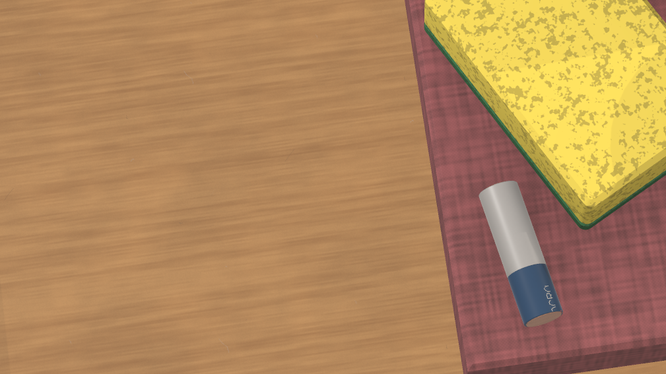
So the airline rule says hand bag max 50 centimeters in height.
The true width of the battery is 1.4 centimeters.
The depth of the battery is 86.2 centimeters.
